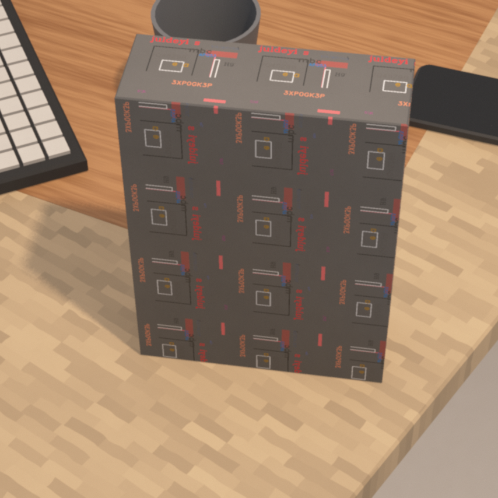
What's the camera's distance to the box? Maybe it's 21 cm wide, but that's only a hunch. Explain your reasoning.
Actual size ≈ 15.6 cm
Edge pixels: (124, 193), (399, 220)
Size in pixels = √((399 − 124)² + (220 − 193)²) = 276 px
Focal length ≈ 1380 px
Distance = focal length × actual size ÷ size in pixels = 1380 × 15.6 ÷ 276 = 78.0 cm
